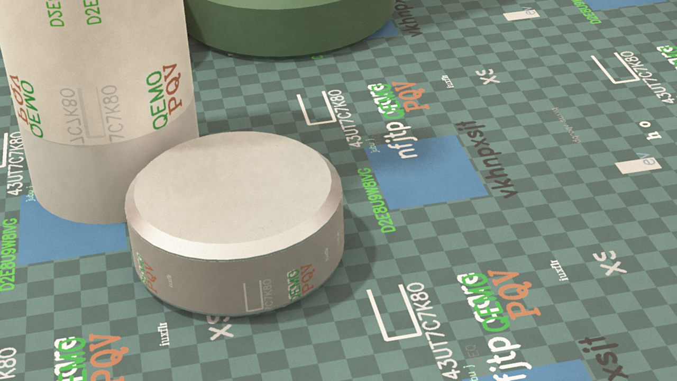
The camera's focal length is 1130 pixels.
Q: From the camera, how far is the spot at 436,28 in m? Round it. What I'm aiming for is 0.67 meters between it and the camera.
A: 0.62 meters
